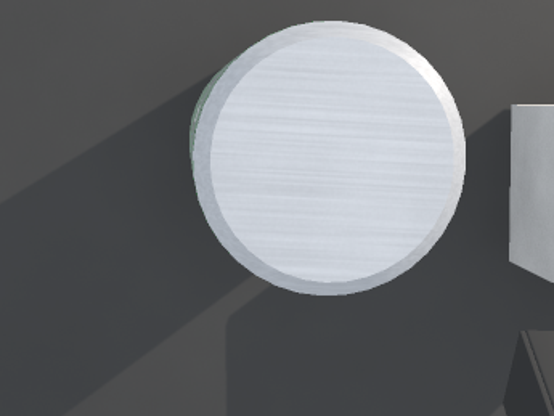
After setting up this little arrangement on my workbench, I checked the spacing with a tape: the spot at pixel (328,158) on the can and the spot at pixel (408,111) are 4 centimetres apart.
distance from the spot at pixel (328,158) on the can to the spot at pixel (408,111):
4 centimetres.
